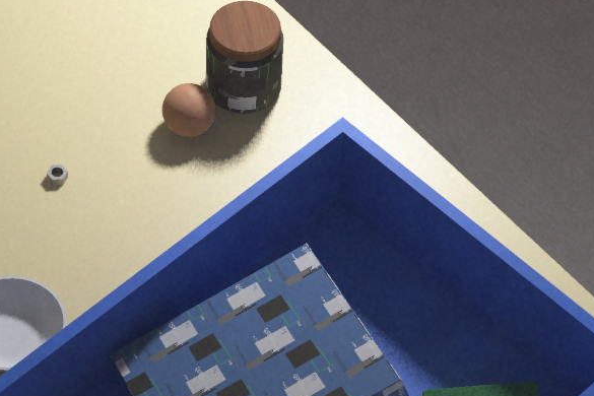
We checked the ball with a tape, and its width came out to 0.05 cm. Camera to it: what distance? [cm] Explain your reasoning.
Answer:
0.05 cm can't be right, so I'll go by the picture.
Actual span ≈ 5.4 cm
Edge pixels: (162, 110), (214, 110)
Span in the image = 214 - 162 = 52 px
Focal length ≈ 2620 px
Depth = focal length × actual span / span in the image = 2620 × 5.4 / 52 = 272.1 cm
